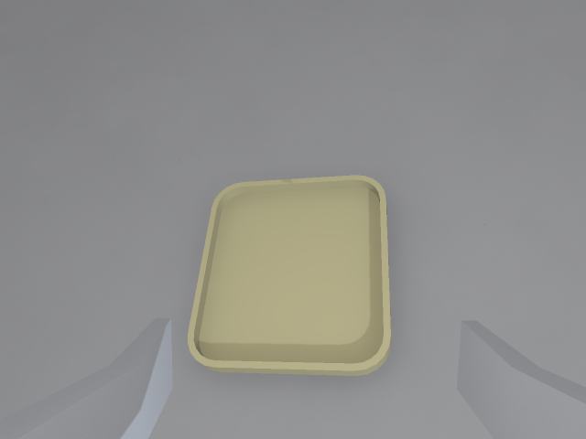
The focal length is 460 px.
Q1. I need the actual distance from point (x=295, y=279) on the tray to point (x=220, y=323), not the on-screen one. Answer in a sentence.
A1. The distance is about 47 mm.

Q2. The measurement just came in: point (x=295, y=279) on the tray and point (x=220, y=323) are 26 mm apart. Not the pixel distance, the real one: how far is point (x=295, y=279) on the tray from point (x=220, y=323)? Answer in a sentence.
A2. It comes to 26 mm.

